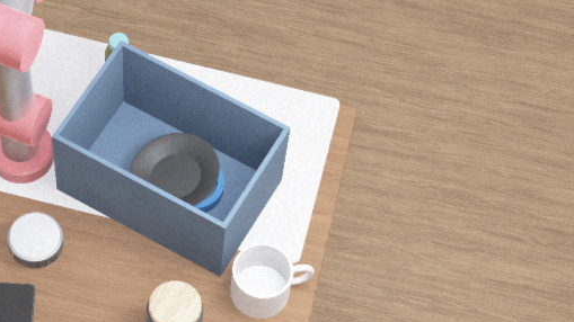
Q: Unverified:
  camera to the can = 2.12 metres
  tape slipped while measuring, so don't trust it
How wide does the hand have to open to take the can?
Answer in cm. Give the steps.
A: Distance ≈ 256.9 cm
Endpoints: (8, 240), (62, 240)
Apparent size = 62 − 8 = 54 px
Focal length ≈ 1660 px
True size = distance × apparent size / focal length = 256.9 × 54 / 1660 = 8.4 cm
